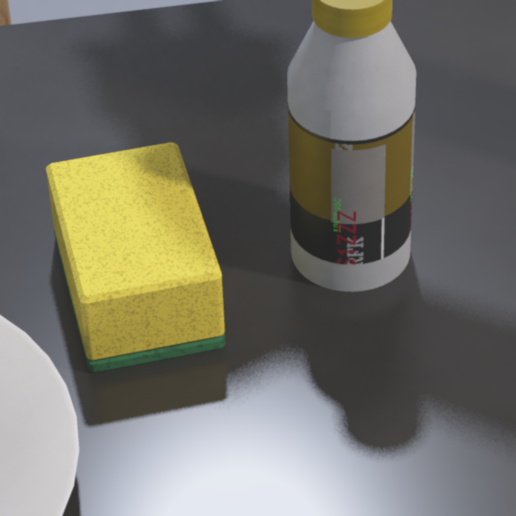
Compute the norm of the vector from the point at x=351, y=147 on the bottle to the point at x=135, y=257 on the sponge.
Looks like 9.4 cm.
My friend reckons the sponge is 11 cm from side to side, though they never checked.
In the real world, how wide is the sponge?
Just about 5.9 cm.
